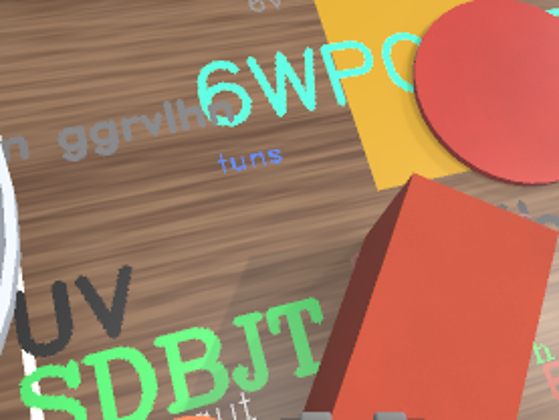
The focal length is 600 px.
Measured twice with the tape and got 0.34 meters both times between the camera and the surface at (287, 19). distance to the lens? From what you told me, 0.34 meters.
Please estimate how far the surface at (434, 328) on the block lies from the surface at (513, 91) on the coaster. It comes to 0.185 meters.
